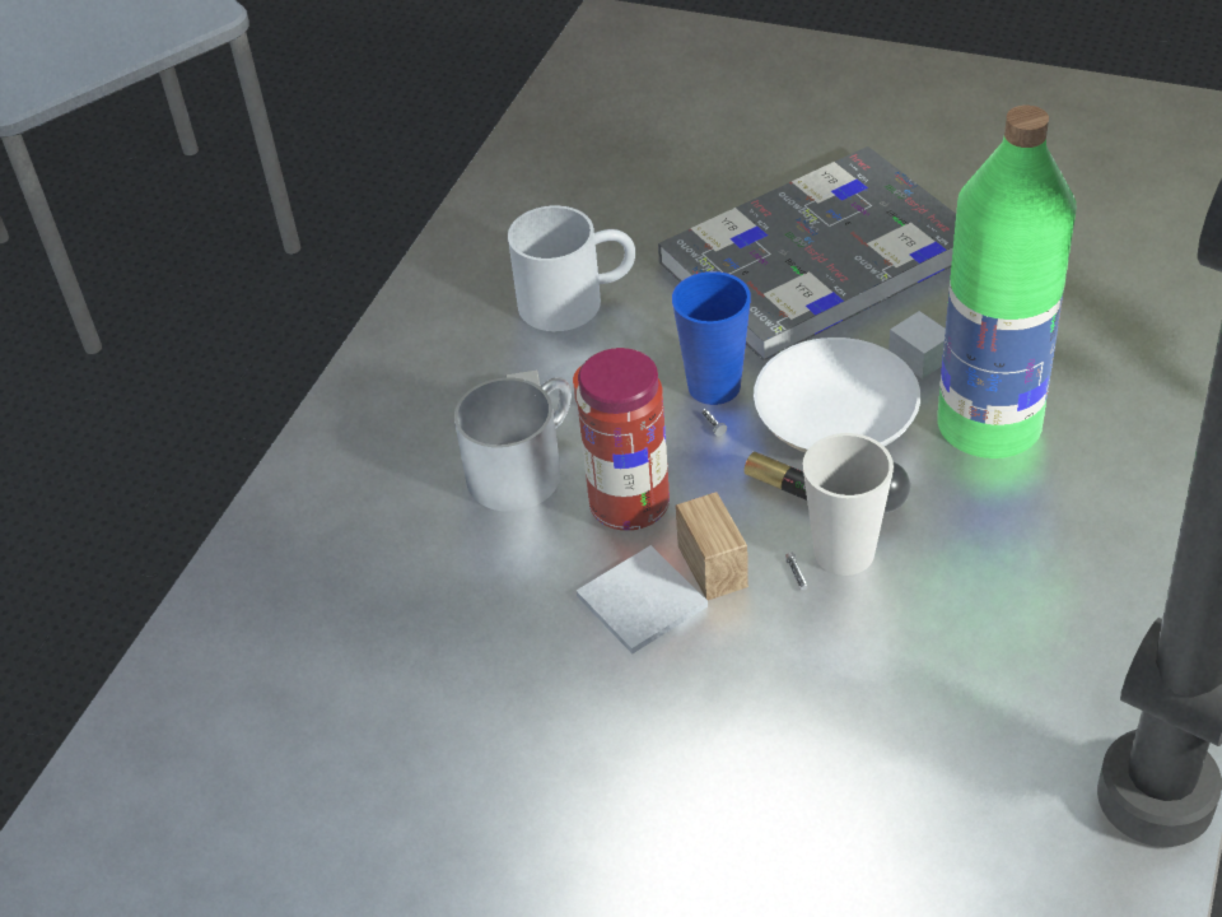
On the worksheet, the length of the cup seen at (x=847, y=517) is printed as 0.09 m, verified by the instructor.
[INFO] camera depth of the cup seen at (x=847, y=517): 1.04 m
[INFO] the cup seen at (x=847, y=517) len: 0.09 m
